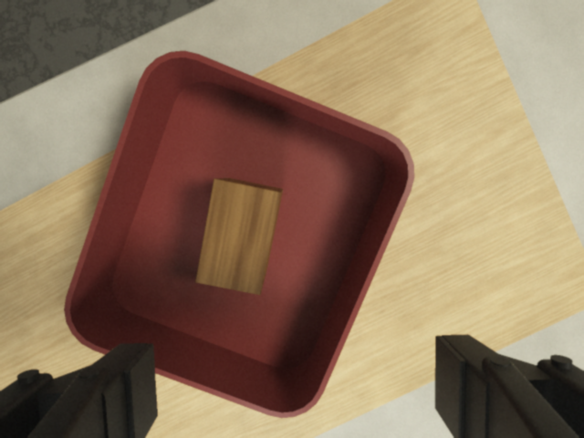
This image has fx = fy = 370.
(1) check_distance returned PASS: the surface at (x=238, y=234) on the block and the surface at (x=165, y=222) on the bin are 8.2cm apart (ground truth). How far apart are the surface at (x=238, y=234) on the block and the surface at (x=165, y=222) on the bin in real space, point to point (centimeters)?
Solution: 8.2 centimetres
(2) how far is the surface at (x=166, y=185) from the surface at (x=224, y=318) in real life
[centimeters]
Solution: 10.7 centimetres
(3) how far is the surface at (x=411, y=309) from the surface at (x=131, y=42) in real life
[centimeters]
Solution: 27.9 centimetres
